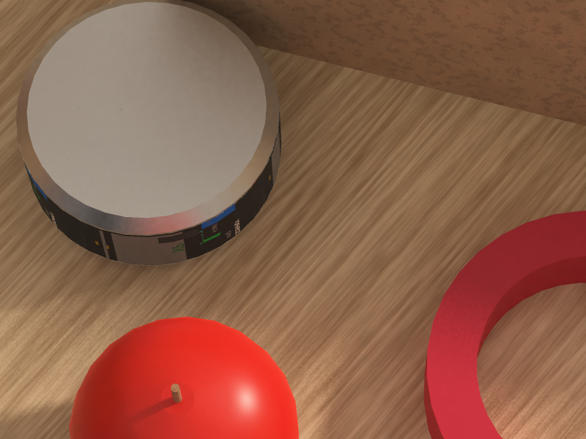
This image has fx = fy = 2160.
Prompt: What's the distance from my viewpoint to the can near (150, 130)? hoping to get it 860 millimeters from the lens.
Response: 691 millimeters

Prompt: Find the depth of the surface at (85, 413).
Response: 637 millimeters

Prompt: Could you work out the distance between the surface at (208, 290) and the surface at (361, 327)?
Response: 51 millimeters

